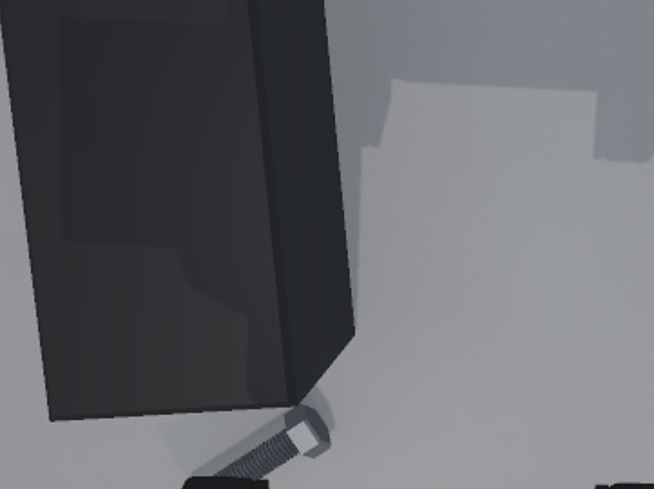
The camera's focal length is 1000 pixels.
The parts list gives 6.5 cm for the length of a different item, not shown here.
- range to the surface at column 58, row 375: 15.2 cm
